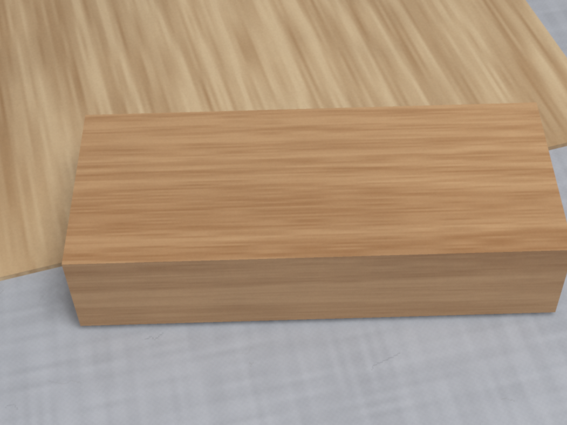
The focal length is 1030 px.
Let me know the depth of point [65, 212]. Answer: 0.277 meters
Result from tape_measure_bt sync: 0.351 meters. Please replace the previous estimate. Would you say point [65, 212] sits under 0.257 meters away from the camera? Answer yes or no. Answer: no
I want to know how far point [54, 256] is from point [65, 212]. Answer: 0.019 meters
